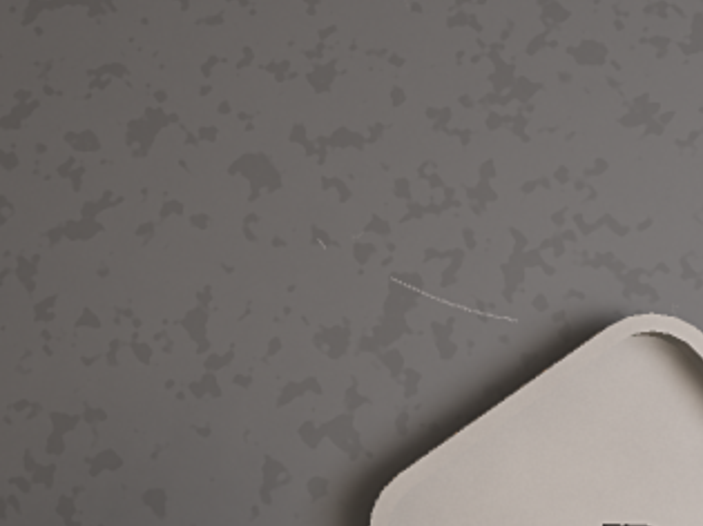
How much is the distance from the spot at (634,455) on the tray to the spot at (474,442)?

1.6 inches.

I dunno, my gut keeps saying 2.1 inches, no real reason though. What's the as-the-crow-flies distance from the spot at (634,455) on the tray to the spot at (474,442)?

1.6 inches.

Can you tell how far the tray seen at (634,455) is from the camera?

9.3 inches.

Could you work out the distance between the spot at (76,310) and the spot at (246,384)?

2 inches.

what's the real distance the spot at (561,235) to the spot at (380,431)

2.8 inches.

